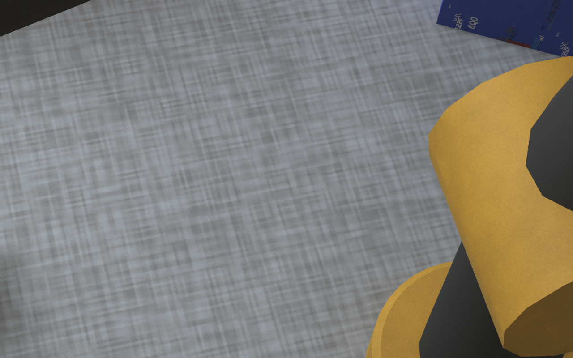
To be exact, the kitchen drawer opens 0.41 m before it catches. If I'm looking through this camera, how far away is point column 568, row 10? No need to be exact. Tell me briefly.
Close to 0.82 m.
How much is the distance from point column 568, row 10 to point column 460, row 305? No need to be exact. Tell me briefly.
About 0.26 m apart.
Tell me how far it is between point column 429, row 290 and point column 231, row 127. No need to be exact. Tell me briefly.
roughly 0.16 m
